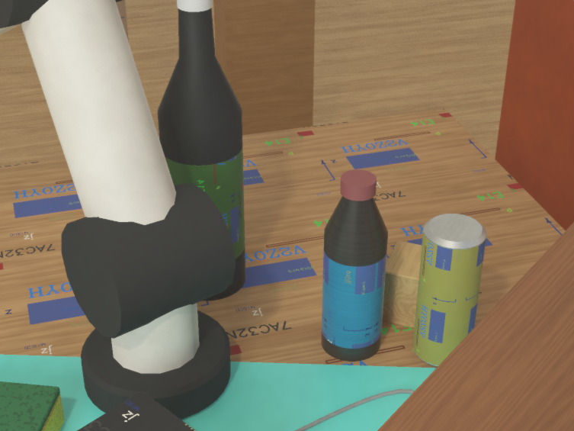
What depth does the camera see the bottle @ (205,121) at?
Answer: The depth is 88.2 cm.
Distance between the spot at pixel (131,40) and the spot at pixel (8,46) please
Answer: 40.6 cm
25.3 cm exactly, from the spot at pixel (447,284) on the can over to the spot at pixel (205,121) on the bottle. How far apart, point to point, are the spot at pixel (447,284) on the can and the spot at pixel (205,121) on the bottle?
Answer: Straight line: 25.3 cm.
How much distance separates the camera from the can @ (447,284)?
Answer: The depth is 84.3 cm.
